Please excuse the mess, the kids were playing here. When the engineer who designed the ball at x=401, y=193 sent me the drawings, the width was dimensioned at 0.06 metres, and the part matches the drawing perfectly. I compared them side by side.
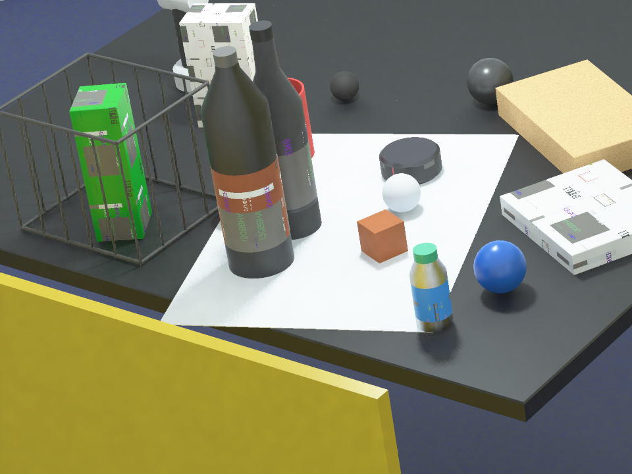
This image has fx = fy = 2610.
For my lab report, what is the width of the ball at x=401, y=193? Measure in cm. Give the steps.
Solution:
Physical size = 6.0 cm (from the question)
There's nothing to calculate: the width is 6.0 cm.
